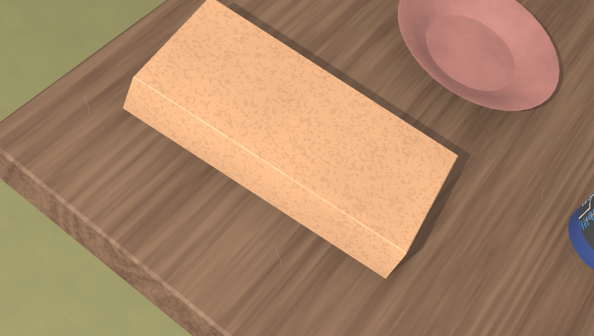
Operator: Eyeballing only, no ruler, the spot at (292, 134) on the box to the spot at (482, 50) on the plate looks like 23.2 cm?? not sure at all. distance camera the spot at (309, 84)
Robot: Around 72.4 cm.
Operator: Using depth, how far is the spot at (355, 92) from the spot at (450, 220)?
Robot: Around 11.9 cm.
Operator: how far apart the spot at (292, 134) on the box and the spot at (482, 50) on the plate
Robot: Around 24.9 cm.
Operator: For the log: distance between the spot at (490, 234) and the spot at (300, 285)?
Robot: Around 16.8 cm.
